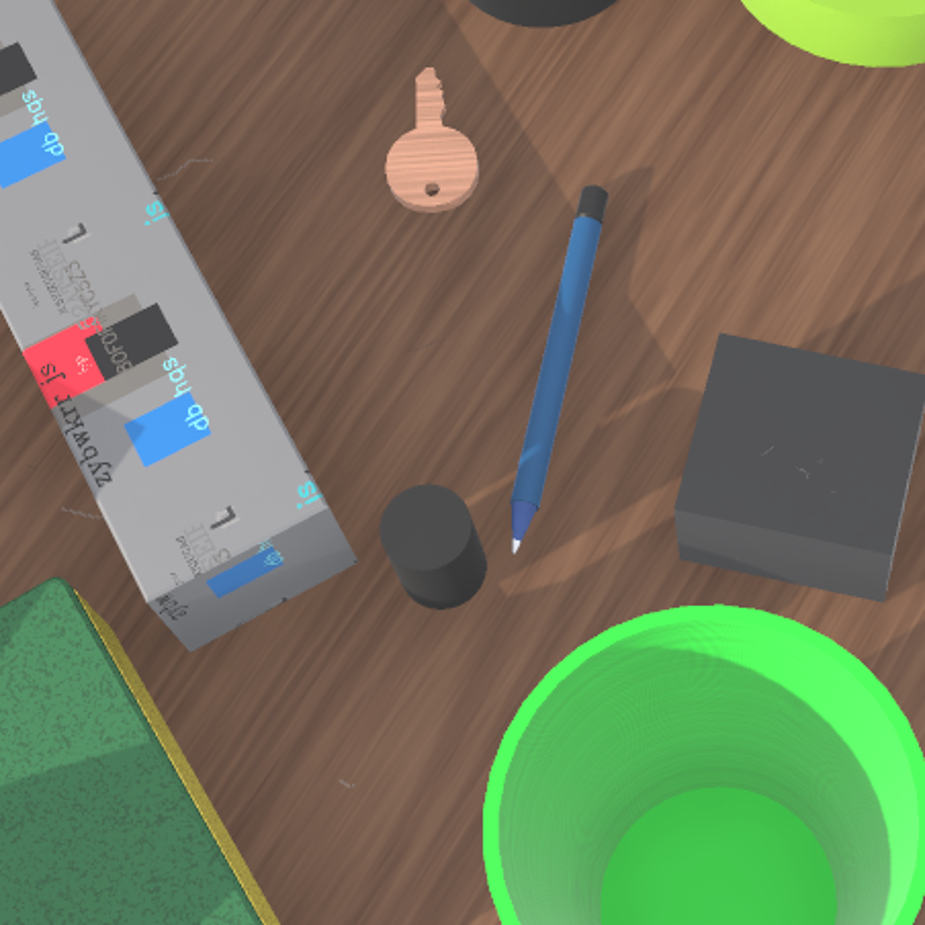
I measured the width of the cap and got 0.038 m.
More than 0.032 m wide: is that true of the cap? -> yes
